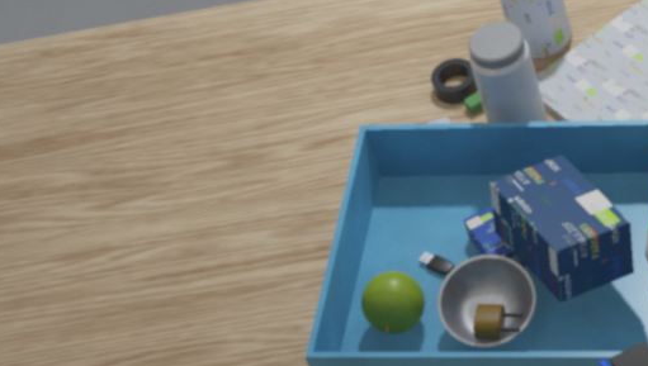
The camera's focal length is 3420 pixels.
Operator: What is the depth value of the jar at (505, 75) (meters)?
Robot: About 3.39 metres
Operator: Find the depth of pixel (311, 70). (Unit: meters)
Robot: About 3.64 metres
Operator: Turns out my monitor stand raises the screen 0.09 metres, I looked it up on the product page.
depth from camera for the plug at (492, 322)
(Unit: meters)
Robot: About 3.3 metres
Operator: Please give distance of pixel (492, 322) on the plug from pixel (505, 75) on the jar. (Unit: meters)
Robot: About 0.26 metres
